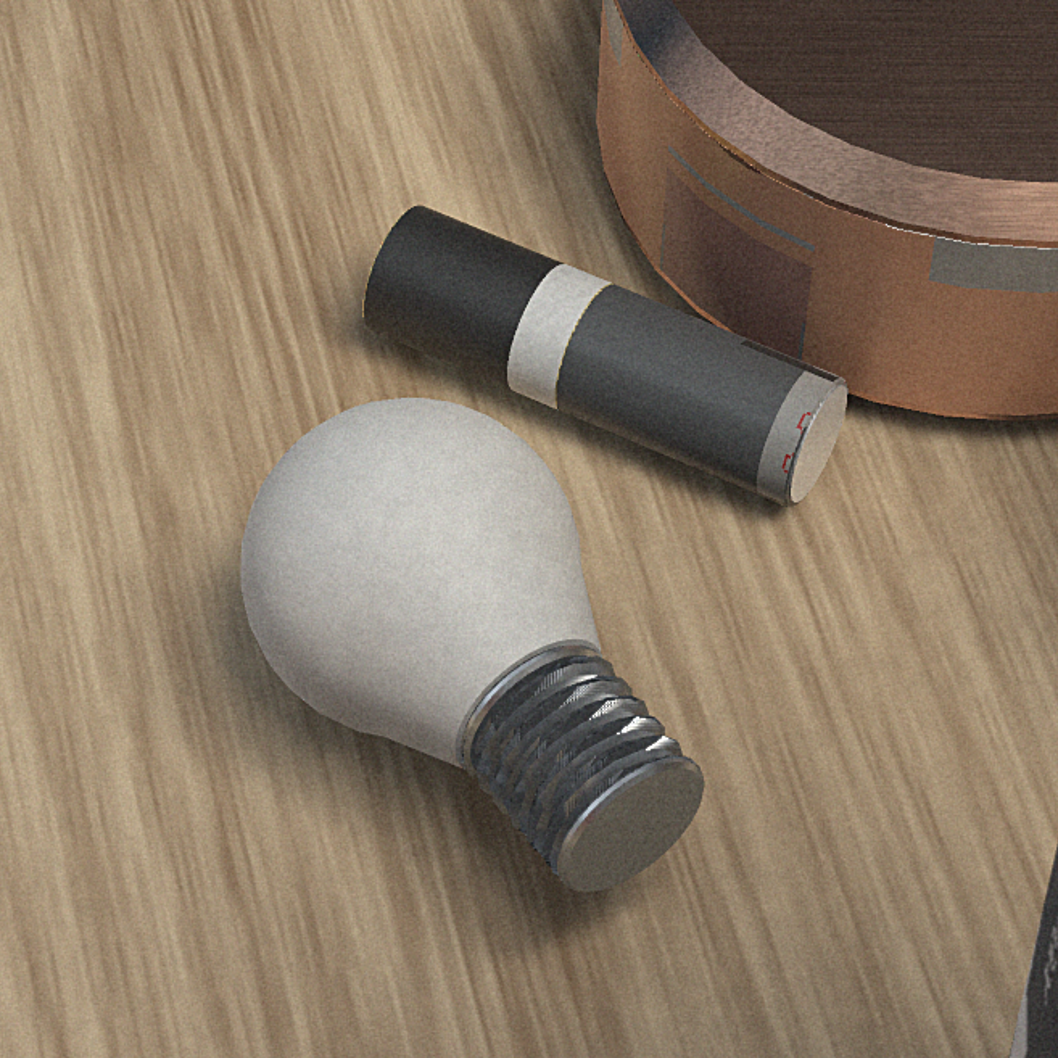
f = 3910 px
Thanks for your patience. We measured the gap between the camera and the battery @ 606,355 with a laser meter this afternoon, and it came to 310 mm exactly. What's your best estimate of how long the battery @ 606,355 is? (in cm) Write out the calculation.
Distance ≈ 31.0 cm, as given
Endpoints: (374, 260), (831, 449)
Size in the image = sqrt((831 - 374)^2 + (449 - 260)^2) = 495 px
Physical size = distance * size in the image / focal length = 31.0 * 495 / 3910 = 3.9 cm
